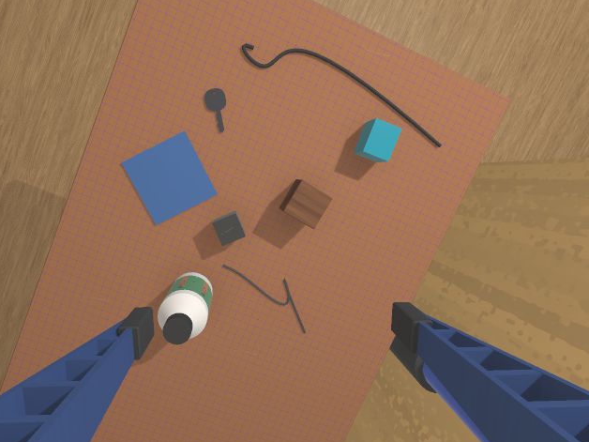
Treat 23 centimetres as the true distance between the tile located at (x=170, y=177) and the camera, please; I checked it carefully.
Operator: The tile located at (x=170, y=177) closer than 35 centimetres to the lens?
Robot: Yes.
